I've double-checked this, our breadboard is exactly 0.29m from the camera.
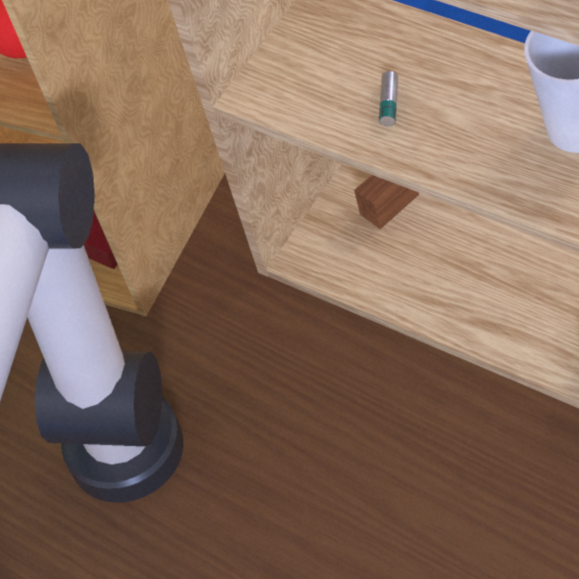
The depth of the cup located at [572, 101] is 1.38m.
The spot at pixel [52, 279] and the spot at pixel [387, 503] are 0.38m apart.
